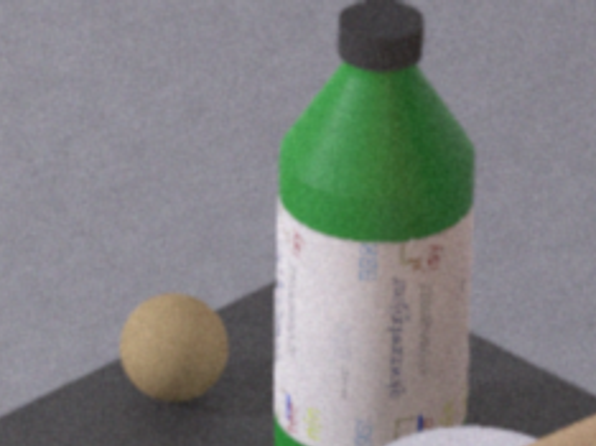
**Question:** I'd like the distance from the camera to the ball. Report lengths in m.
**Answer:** Close to 2.16 meters.

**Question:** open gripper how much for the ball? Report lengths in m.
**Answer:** Somewhere near 0.04 meters.

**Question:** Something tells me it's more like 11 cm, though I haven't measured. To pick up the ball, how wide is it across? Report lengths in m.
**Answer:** That'd be about 0.04 meters.

